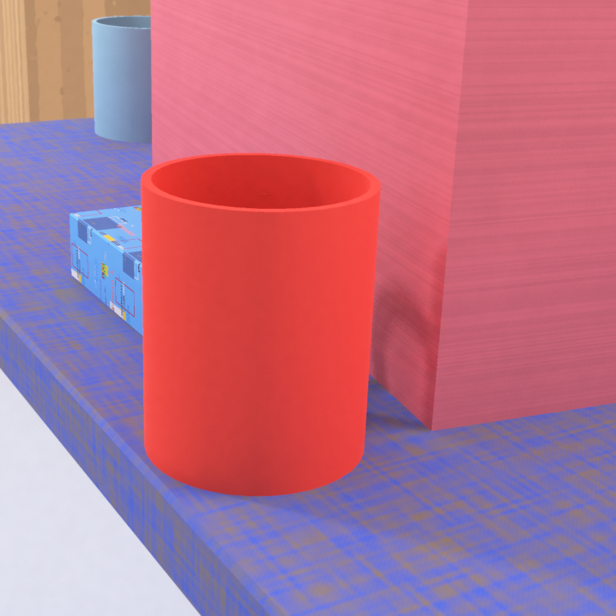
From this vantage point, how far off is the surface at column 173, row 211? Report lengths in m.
0.318
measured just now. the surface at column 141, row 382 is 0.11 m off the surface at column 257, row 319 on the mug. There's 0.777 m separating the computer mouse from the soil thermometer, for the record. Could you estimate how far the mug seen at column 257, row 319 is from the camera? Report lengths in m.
0.326
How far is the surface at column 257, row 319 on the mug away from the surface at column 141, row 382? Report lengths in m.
0.11
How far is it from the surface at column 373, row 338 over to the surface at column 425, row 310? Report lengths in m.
0.046
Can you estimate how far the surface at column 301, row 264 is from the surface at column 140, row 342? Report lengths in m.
0.154
